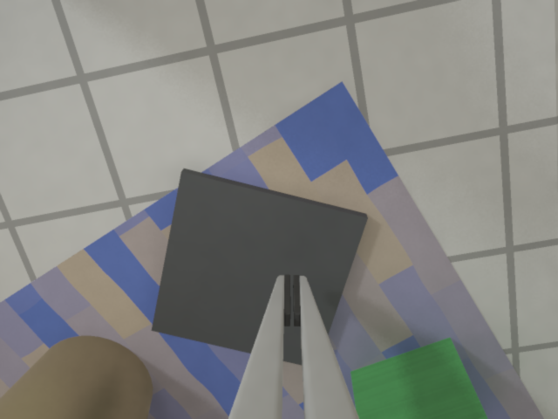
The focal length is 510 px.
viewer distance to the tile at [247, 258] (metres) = 0.182
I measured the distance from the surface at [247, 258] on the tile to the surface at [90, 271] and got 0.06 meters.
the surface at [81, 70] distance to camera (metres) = 0.165
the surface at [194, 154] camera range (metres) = 0.174
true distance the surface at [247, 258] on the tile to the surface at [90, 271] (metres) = 0.06
